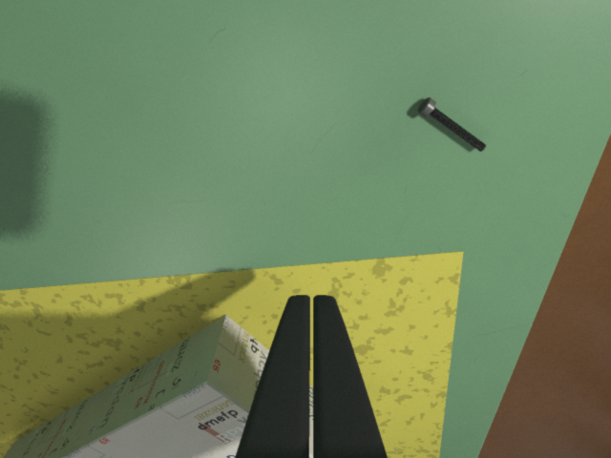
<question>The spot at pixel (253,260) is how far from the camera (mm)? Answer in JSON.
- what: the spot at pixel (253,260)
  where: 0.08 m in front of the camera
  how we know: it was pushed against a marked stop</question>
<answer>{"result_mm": 80}</answer>
